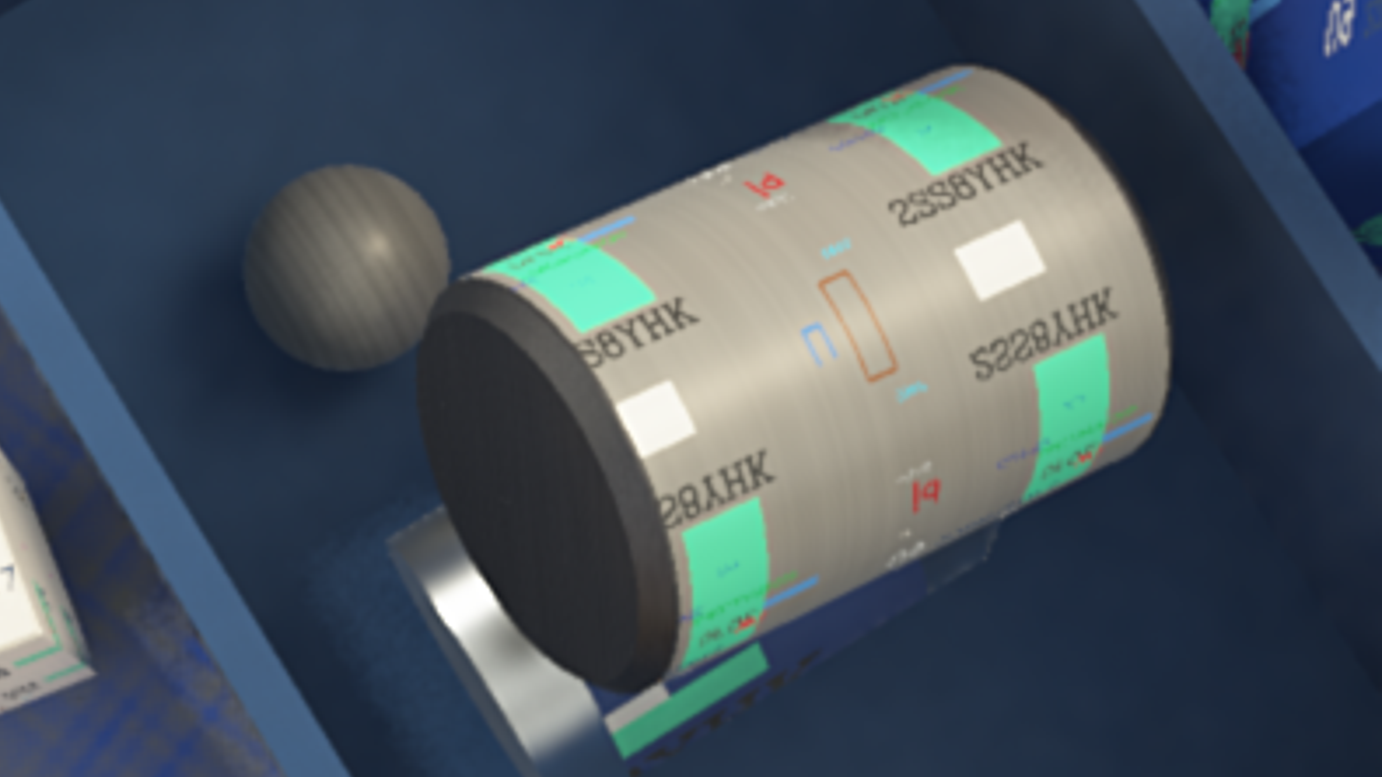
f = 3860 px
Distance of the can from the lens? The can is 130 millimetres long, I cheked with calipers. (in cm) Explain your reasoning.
Physical size: about 13.0 cm (from the question)
Endpoints: (456, 533), (1134, 199)
Apparent size = sqrt((1134 - 456)^2 + (533 - 199)^2) = 756 px
Distance = focal length * physical size / apparent size = 3860 * 13.0 / 756 = 66.4 cm
